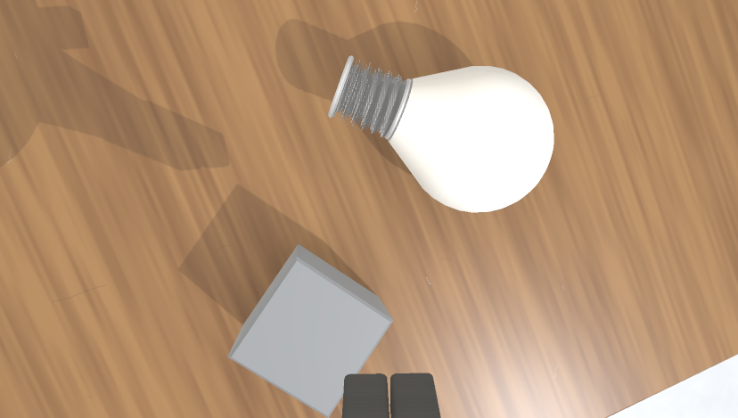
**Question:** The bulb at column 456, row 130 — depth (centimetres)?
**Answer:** I'd estimate 17.5 centimetres.

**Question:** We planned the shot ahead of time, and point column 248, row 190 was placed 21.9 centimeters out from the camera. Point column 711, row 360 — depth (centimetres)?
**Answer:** 25 centimetres from the camera.

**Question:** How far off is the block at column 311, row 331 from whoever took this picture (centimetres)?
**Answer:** 18.1 centimetres from the camera.

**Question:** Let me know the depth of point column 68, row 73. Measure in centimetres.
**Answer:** The camera is 20.8 centimetres from point column 68, row 73.

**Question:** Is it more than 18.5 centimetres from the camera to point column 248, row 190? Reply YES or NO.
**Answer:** YES

